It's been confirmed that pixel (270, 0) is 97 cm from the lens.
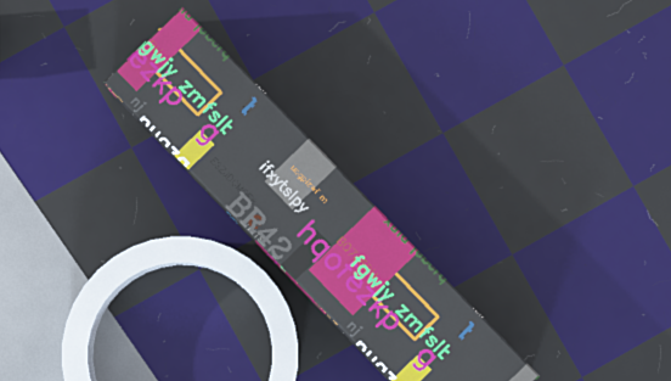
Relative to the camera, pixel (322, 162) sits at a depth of 92 cm.
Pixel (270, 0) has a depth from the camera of 97 cm.
